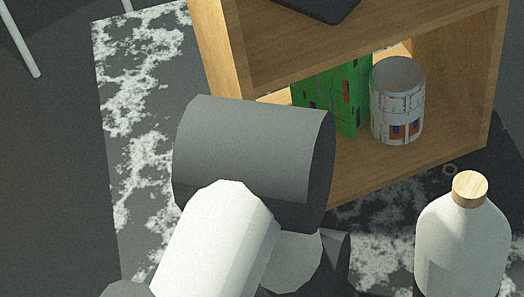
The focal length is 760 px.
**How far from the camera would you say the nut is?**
About 104.5 centimeters

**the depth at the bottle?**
About 68.6 centimeters

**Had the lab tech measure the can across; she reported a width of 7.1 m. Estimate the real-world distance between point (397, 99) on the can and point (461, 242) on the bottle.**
About 33.7 centimeters

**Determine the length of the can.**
About 12.5 centimeters

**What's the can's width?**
I think there's been a mix-up: it looks like 7.1 centimeters, not 7.1 m.

